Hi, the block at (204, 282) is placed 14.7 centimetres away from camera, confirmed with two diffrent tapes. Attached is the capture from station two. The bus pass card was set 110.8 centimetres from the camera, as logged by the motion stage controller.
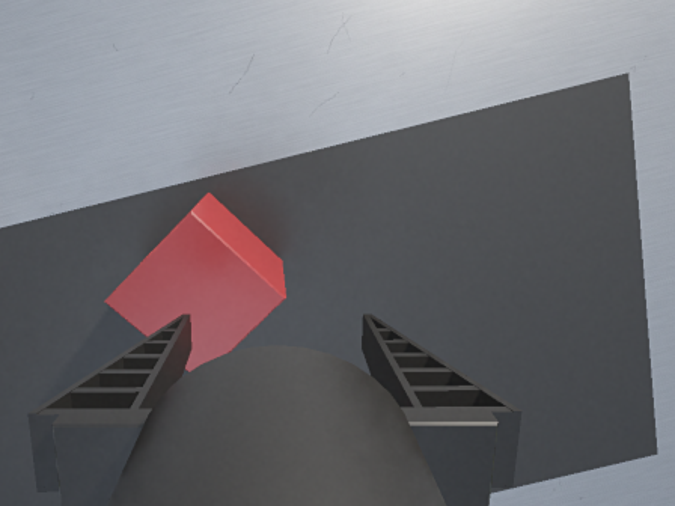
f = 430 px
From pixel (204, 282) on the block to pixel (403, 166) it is 10 centimetres.
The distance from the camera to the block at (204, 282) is 14.7 centimetres.
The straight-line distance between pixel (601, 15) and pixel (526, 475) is 22.3 centimetres.
